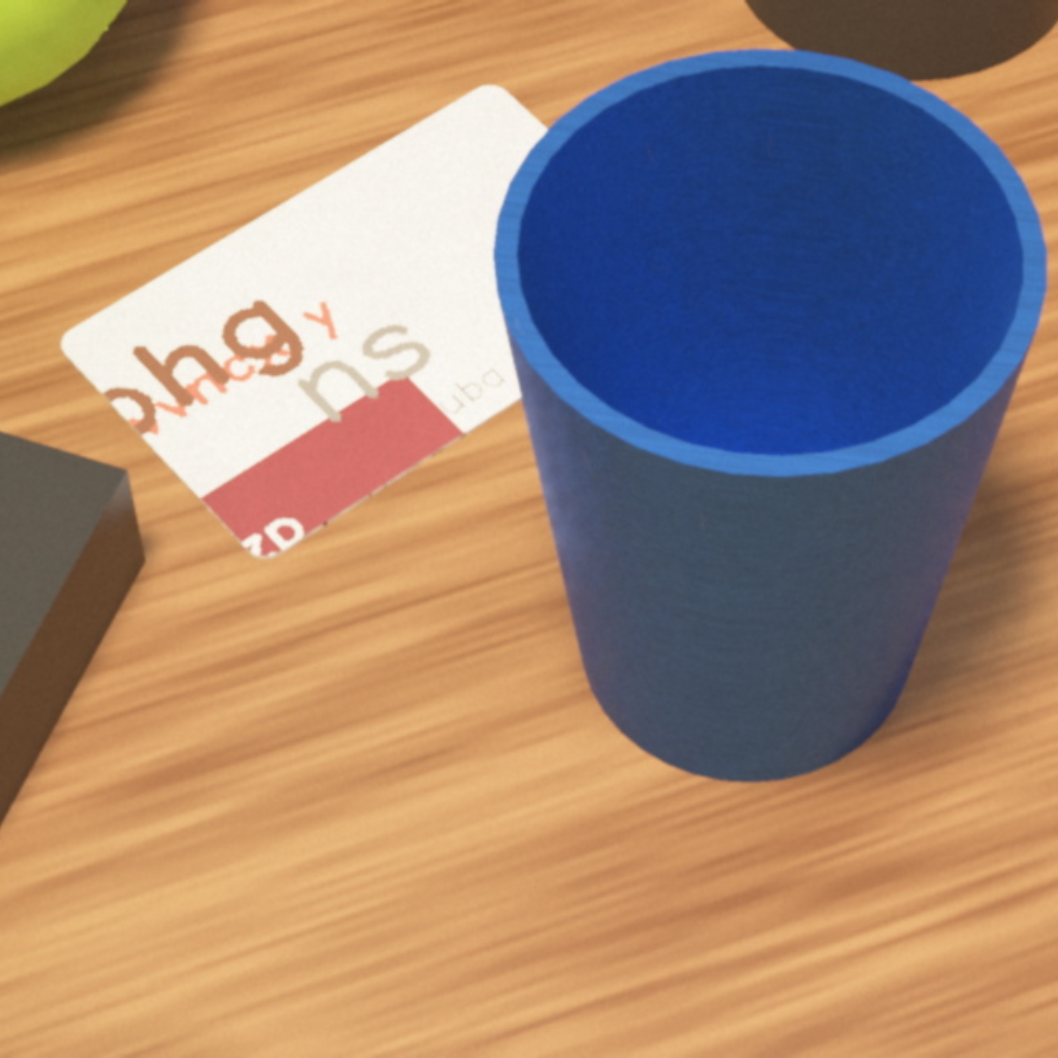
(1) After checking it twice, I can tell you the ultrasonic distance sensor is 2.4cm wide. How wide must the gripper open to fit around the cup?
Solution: Probably around 6cm.
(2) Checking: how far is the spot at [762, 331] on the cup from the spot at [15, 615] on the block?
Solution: The distance is about 11cm.
